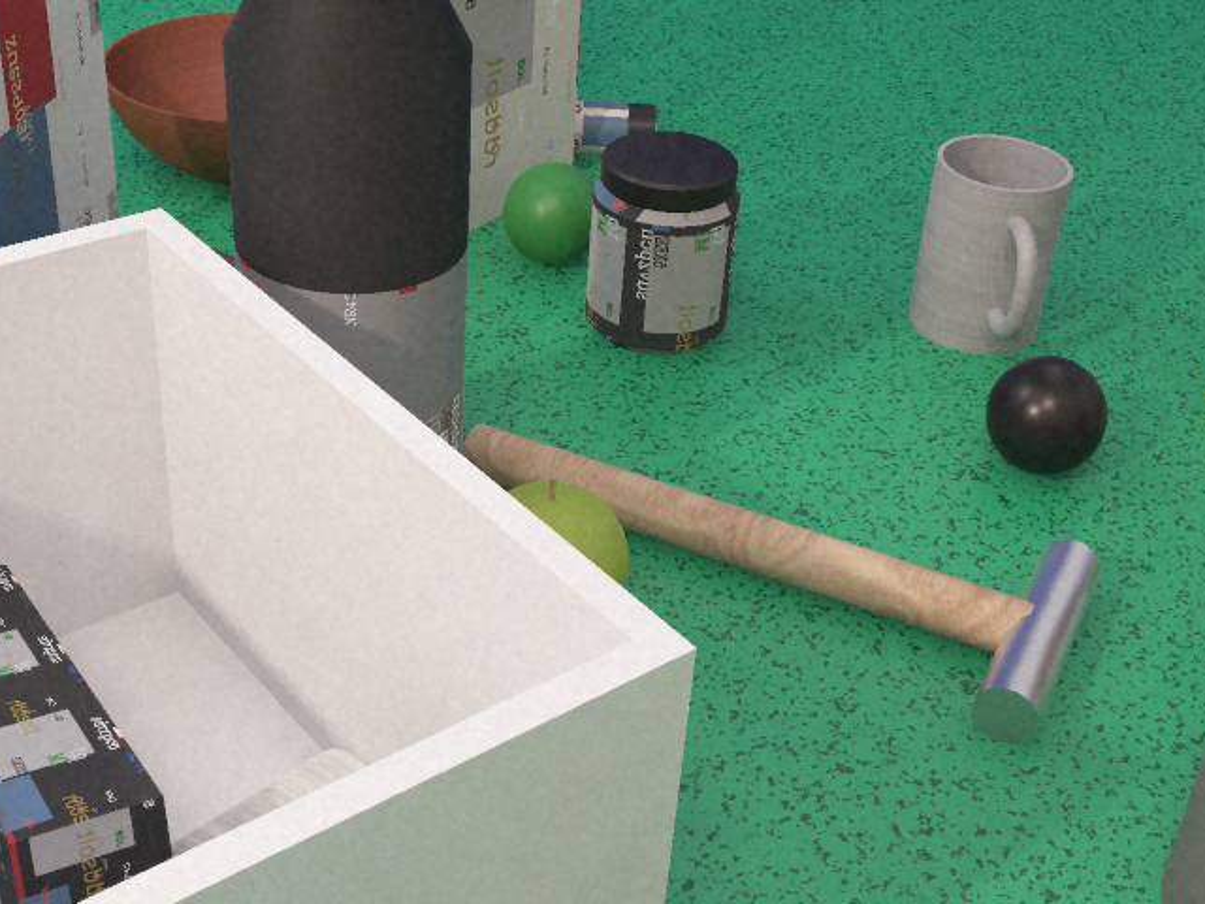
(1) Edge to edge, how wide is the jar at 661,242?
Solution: 7.3 centimetres, roughly.
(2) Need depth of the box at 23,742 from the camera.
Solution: Approximately 51.1 centimetres.
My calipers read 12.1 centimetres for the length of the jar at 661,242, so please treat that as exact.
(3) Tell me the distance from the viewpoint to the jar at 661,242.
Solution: 94 centimetres.
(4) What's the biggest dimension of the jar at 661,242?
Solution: 12.1 centimetres end to end.
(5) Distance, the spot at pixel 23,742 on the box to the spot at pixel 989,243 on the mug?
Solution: 61.4 centimetres
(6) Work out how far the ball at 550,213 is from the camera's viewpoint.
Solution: 102.6 centimetres.
